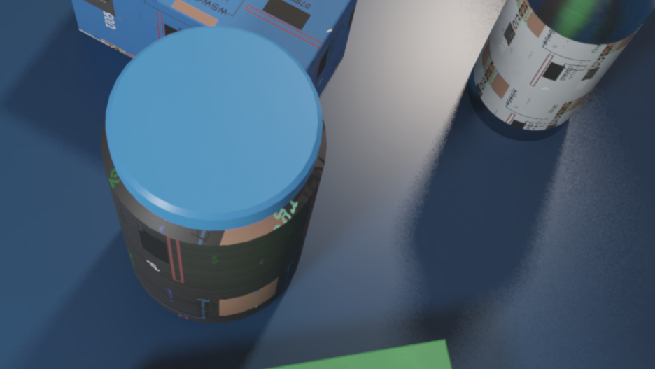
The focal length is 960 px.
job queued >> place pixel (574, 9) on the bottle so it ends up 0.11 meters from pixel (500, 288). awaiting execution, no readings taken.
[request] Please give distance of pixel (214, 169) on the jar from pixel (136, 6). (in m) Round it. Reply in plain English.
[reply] I get 0.16 meters.
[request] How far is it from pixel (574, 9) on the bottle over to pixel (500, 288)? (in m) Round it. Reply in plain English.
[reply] The distance is about 0.15 meters.
